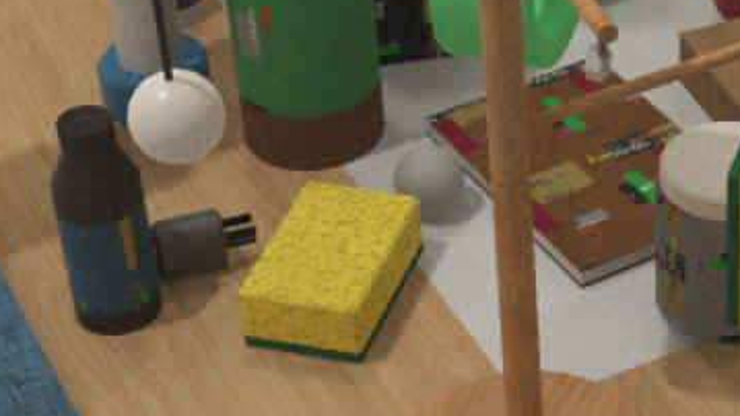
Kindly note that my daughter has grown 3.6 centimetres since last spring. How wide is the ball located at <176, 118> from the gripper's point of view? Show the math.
Depth ~ 98.4 cm
Edge pixels: (128, 117), (223, 117)
Size in the image = 223 - 128 = 95 px
Focal length ~ 2380 px
Real size = depth * size in the image / focal length = 98.4 * 95 / 2380 = 3.9 cm
